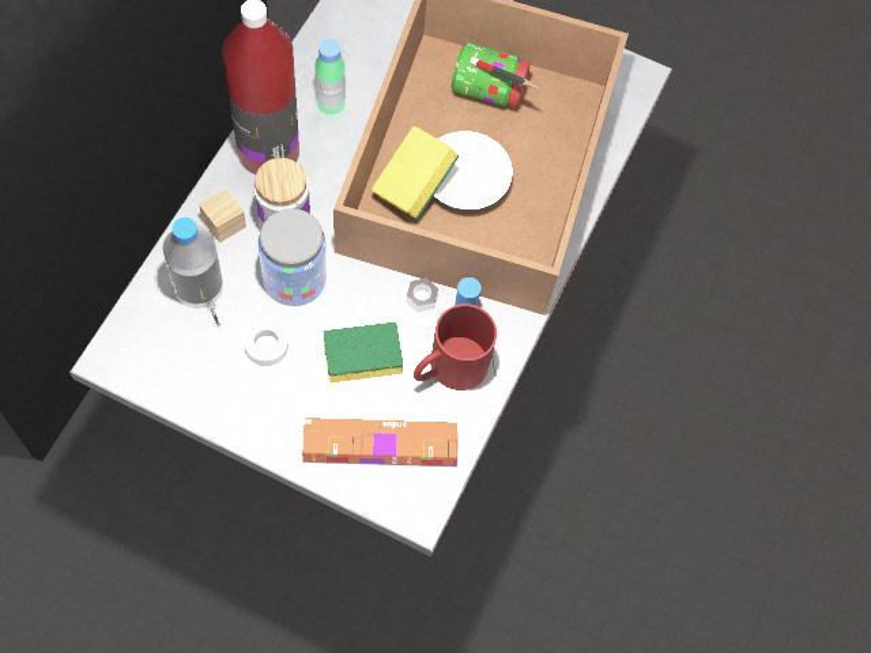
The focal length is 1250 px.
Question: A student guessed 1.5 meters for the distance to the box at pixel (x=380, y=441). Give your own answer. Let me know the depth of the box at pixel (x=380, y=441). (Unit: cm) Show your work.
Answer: Actual size: about 19.3 cm
Opposite edges: (304, 439), (458, 444)
Apparent size = sqrt((458 - 304)^2 + (444 - 439)^2) = 154 px
Distance from the camera = focal length * actual size / apparent size = 1250 * 19.3 / 154 = 156.7 cm
